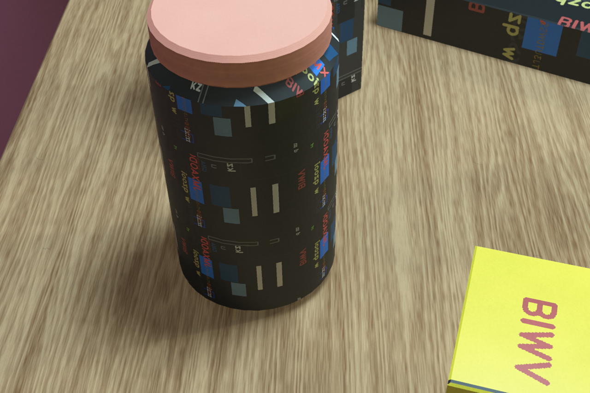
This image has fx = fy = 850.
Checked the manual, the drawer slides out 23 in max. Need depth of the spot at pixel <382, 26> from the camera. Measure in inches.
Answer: 23.7
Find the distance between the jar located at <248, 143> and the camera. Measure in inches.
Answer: 13.3
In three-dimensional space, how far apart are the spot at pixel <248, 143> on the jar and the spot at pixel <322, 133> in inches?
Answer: 1.4
